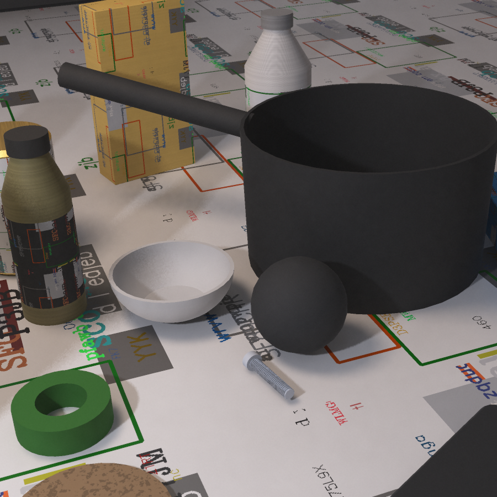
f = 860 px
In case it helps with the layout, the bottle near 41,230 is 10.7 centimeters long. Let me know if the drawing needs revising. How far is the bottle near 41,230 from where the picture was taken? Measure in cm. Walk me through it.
Actual span: about 10.7 cm (given)
Endpoints: (23, 126), (59, 324)
Span in the image = sqrt((59 - 23)^2 + (324 - 126)^2) = 201 px
Distance from the camera = focal length * actual span / span in the image = 860 * 10.7 / 201 = 45.8 cm
